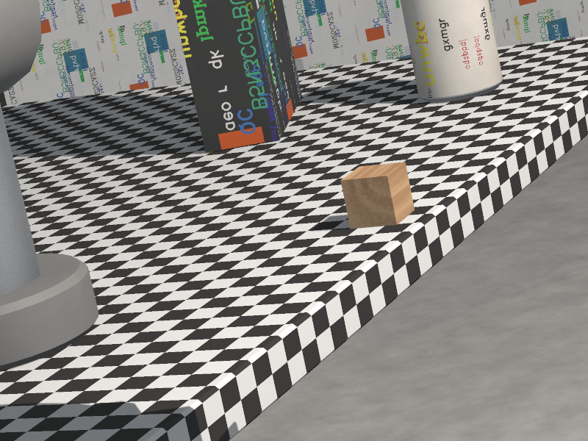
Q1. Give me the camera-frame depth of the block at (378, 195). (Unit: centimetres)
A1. 128.3 cm

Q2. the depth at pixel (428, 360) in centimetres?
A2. 311.4 cm

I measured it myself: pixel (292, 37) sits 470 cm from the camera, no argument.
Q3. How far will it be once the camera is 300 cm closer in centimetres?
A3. 170 cm

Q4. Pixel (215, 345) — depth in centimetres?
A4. 112.6 cm

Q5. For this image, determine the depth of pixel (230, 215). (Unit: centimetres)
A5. 141.1 cm

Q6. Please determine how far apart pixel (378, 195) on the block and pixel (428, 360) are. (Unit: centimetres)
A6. 186.8 cm

